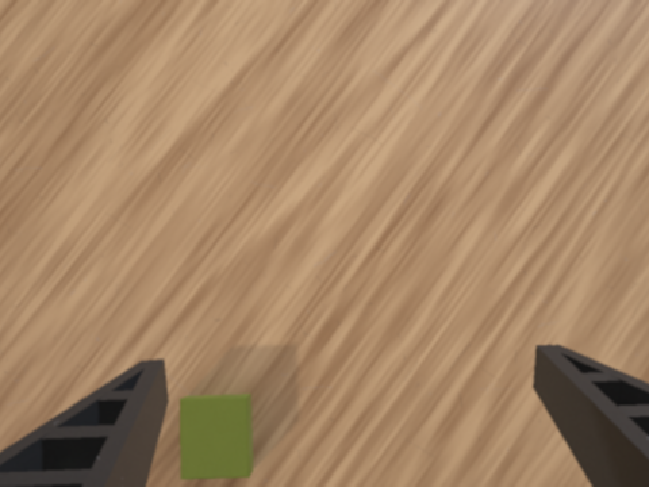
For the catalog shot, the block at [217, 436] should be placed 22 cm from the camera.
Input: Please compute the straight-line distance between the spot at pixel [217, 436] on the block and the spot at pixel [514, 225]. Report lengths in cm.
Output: 15.7 cm
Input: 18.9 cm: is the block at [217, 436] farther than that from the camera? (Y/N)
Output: Y
